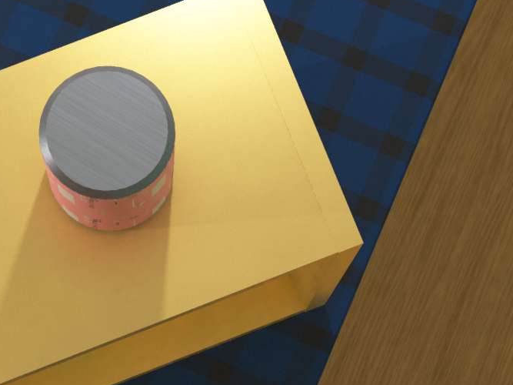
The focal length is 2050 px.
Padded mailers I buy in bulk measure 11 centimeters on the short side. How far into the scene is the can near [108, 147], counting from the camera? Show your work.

Actual size ≈ 7.3 cm
Opposite edges: (44, 164), (175, 131)
Apparent size = √((175 − 44)² + (164 − 131)²) = 135 px
Depth = focal length × actual size / apparent size = 2050 × 7.3 / 135 = 110.9 cm
